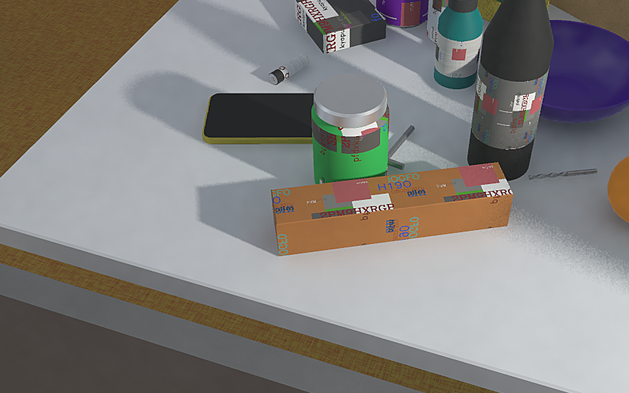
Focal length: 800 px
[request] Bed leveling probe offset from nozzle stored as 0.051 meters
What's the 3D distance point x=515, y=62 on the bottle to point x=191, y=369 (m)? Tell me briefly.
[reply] Around 0.379 meters, point to point.
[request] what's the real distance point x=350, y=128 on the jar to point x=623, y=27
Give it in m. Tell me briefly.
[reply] I'd say 0.417 meters.
